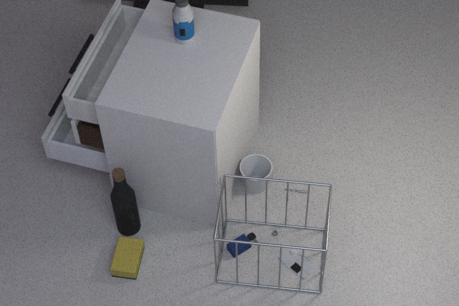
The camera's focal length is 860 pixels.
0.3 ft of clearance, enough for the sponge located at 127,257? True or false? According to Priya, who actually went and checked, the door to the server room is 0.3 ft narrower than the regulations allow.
true

